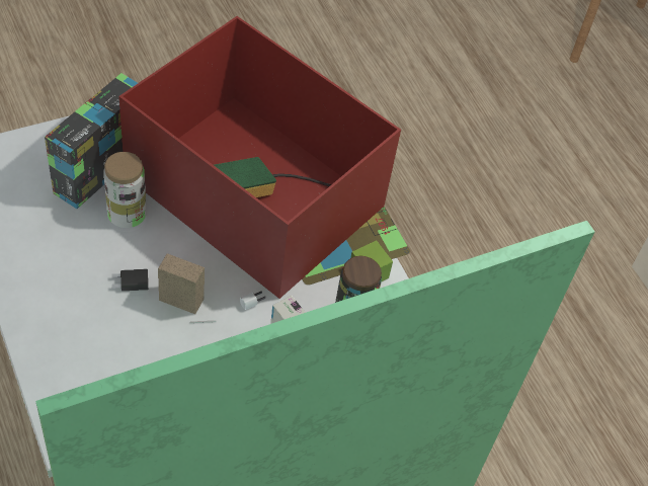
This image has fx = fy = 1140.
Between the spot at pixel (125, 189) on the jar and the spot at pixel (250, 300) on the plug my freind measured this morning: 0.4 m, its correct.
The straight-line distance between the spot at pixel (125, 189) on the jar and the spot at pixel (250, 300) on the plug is 0.4 m.
